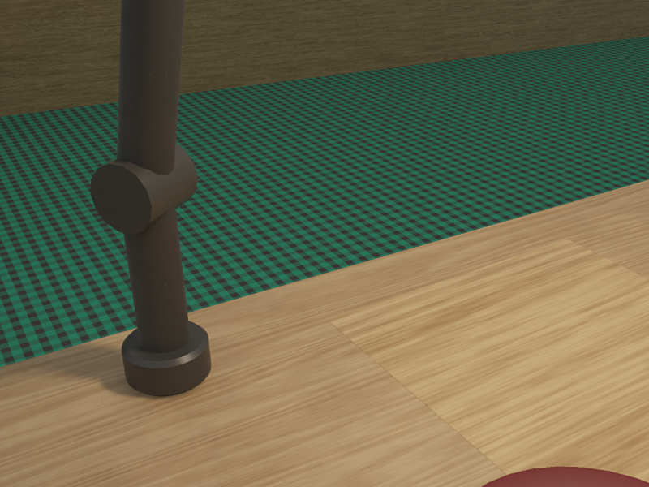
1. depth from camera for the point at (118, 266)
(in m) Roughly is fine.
2.21 m
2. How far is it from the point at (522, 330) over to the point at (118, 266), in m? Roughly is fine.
1.64 m
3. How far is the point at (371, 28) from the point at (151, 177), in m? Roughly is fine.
3.5 m
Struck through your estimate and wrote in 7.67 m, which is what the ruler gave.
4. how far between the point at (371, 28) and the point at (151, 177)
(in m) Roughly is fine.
7.67 m
